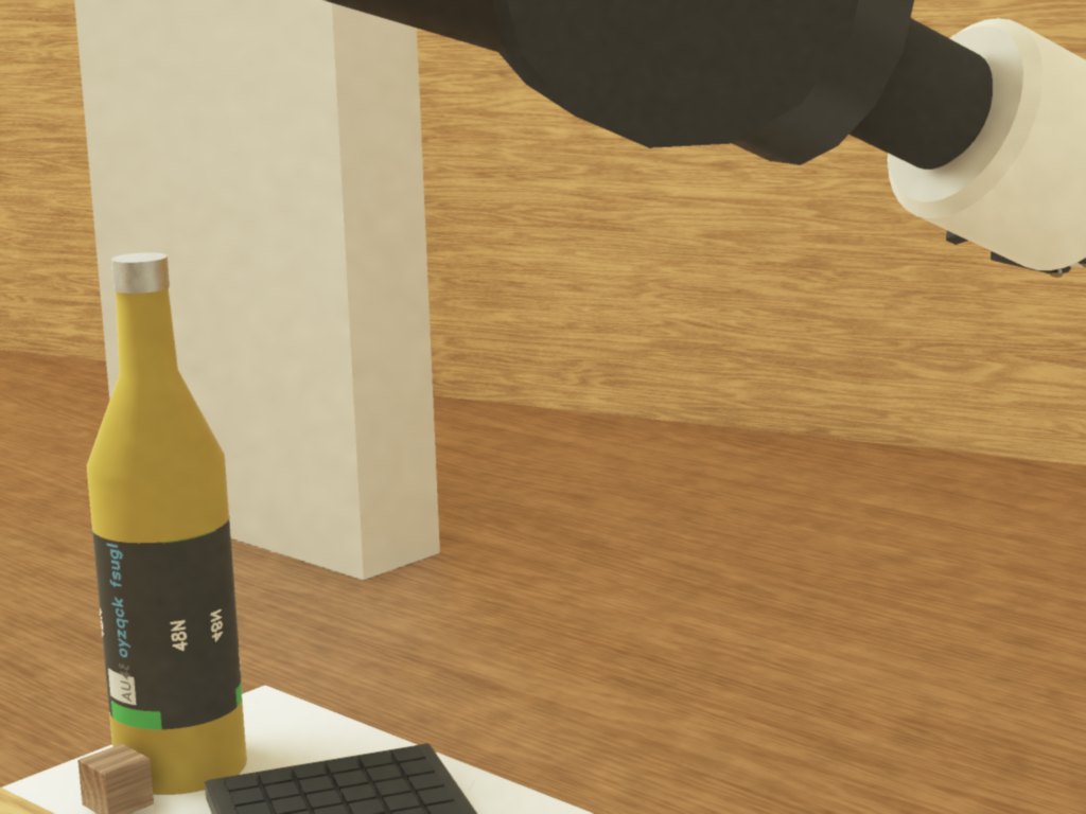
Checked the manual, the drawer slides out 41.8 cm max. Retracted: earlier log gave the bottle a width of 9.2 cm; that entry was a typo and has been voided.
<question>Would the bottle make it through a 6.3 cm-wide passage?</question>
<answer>no</answer>
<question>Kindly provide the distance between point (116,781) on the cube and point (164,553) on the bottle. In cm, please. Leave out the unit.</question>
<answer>12.8</answer>
